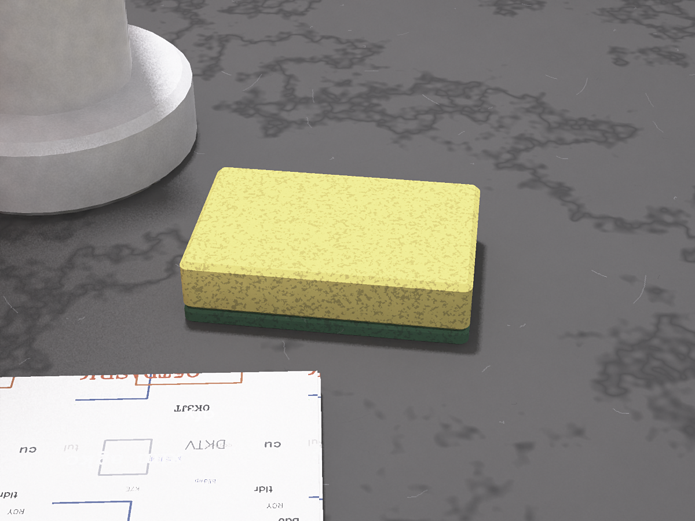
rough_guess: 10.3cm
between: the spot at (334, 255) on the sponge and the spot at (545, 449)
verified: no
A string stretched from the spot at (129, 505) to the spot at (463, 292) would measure 13.5cm.
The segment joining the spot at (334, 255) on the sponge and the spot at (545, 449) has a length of 10.2cm.
